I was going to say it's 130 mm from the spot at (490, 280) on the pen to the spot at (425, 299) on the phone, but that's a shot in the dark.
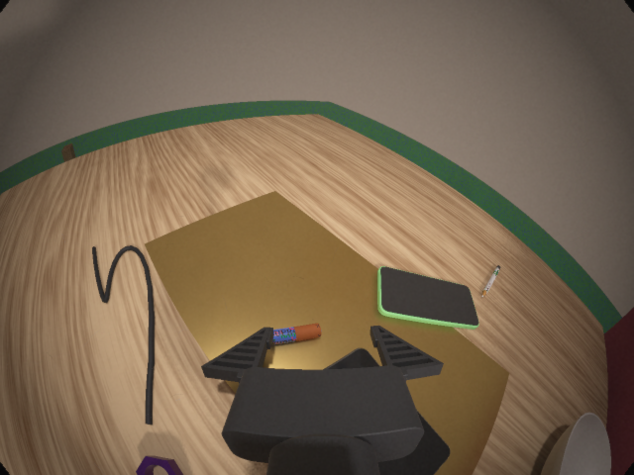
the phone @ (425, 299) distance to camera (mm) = 274
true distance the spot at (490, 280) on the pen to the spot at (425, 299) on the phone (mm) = 163
